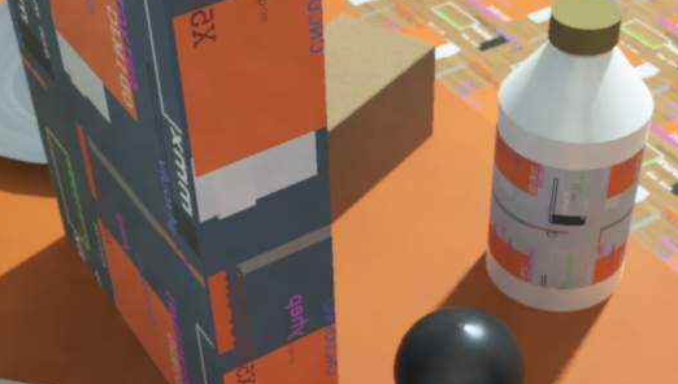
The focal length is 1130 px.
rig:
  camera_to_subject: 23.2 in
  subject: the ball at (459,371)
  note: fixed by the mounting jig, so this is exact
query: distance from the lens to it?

23.2 in from the camera.

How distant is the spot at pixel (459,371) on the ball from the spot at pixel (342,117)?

8.6 in

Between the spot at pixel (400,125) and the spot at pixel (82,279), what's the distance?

9.8 in

